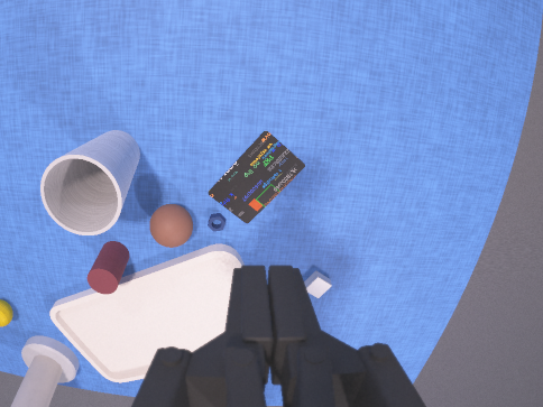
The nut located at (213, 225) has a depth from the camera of 0.372 meters.
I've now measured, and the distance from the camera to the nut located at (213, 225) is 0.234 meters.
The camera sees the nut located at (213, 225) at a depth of 0.234 meters.
